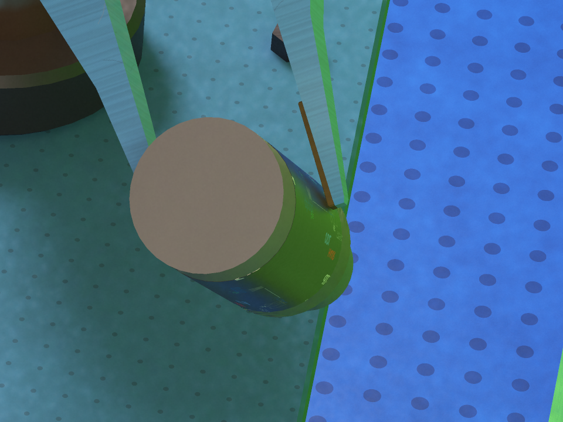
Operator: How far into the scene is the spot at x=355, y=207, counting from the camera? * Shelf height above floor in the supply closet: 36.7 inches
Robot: Its depth is about 94.3 inches.
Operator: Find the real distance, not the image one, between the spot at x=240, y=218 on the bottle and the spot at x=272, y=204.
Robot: Looks like 0.4 inches.
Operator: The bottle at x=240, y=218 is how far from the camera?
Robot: Maybe 36 inches.
